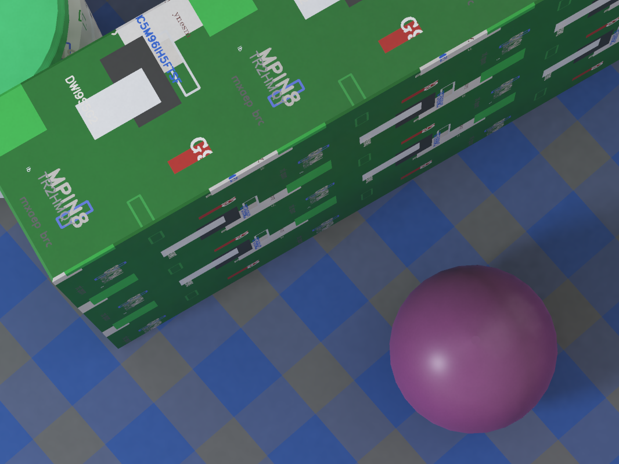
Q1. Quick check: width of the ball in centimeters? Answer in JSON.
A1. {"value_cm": 5.6}

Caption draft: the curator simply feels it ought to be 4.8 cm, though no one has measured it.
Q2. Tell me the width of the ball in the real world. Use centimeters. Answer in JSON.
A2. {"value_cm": 5.6}

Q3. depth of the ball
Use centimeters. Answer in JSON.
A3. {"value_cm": 89}

